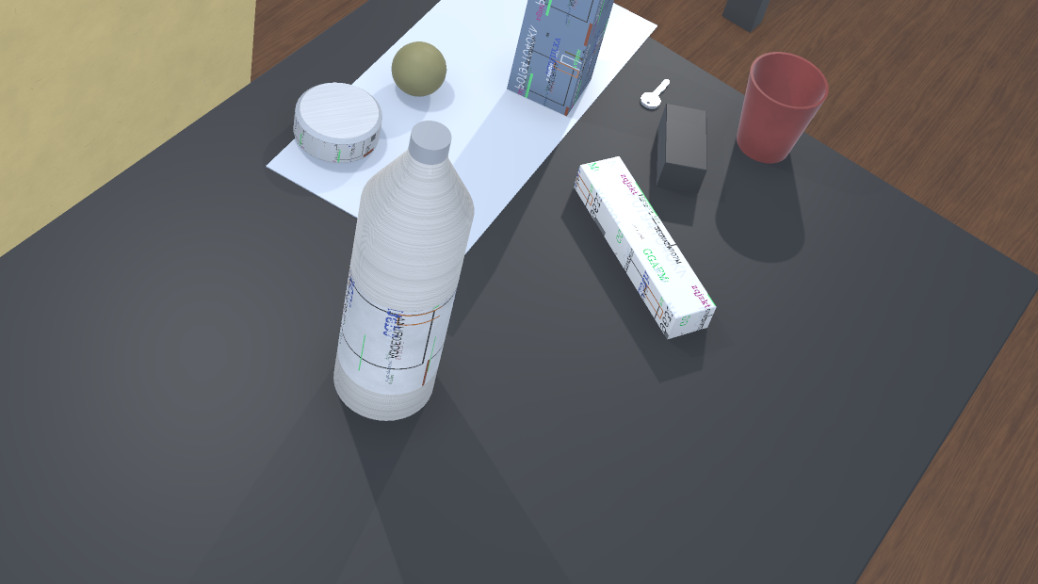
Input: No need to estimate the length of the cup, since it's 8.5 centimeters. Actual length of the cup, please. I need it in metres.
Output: 0.085 m
